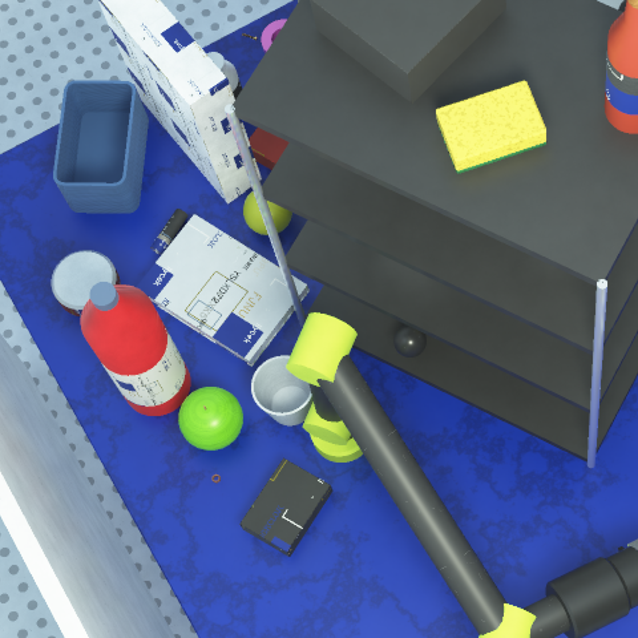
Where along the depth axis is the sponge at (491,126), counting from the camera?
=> approximately 6 feet
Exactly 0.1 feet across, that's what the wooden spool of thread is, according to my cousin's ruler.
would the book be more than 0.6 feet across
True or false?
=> false
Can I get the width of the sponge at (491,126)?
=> approximately 0.2 feet
